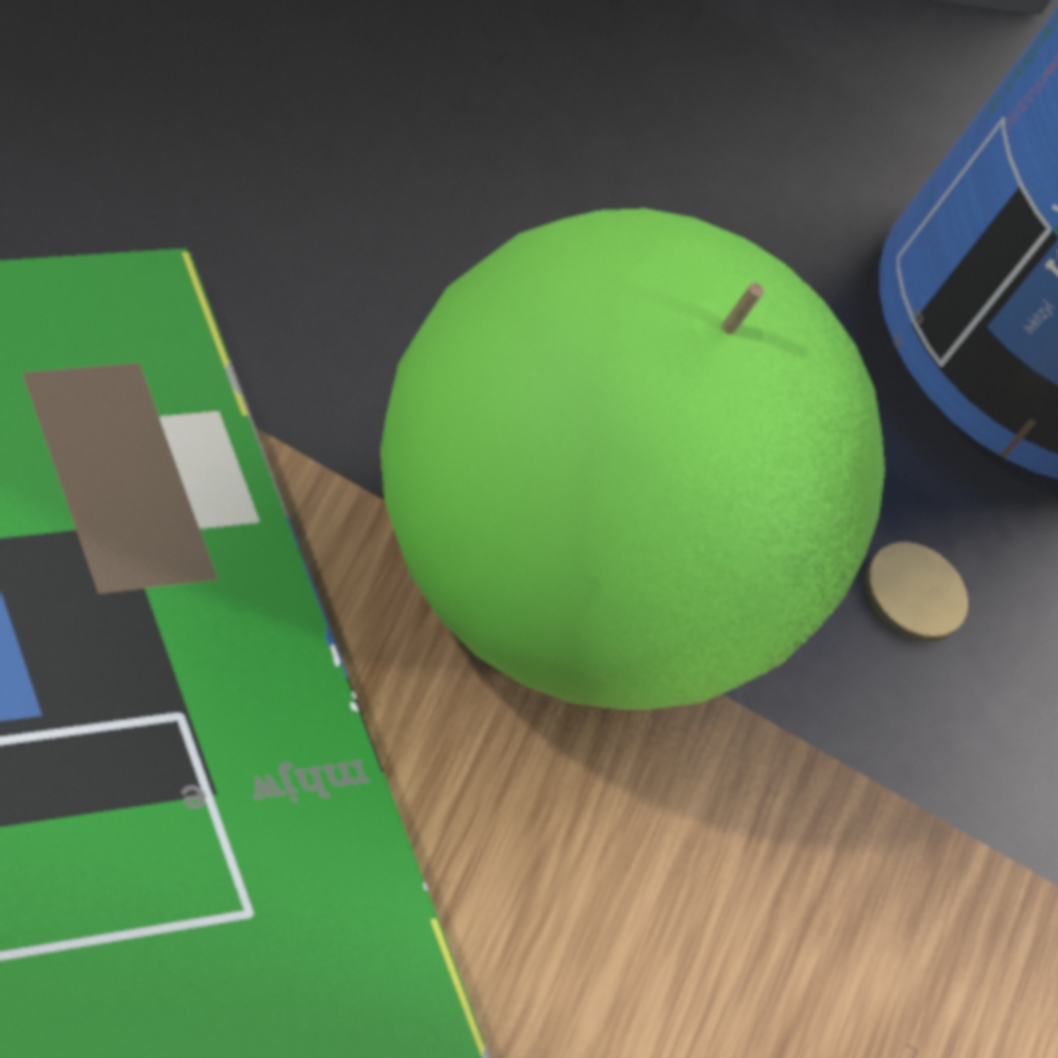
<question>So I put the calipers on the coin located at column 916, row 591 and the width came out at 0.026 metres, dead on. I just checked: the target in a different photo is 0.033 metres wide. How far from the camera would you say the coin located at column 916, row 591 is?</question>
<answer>0.923 metres</answer>
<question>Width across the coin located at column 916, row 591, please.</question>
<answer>0.026 metres</answer>
